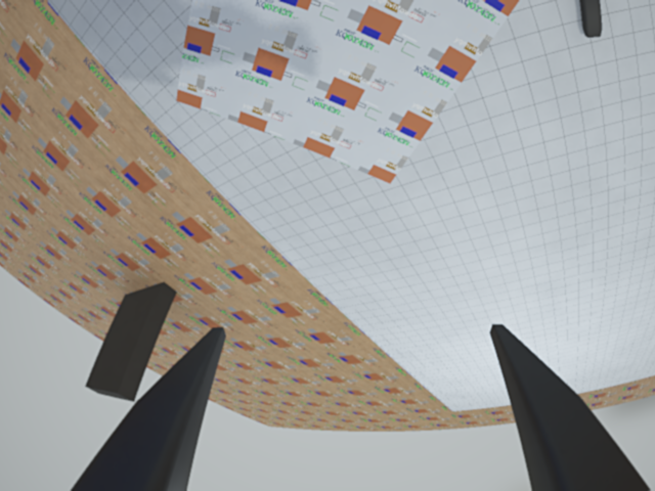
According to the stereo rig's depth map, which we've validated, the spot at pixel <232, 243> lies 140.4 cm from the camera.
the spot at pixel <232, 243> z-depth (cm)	140.4
